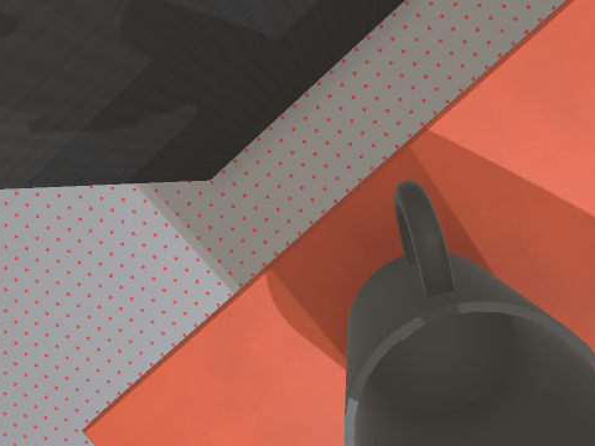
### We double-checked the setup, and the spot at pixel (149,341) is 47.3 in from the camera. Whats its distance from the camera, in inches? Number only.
47.3

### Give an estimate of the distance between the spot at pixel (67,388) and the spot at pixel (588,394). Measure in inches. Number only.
48.8

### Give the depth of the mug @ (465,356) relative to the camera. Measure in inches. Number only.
11.6

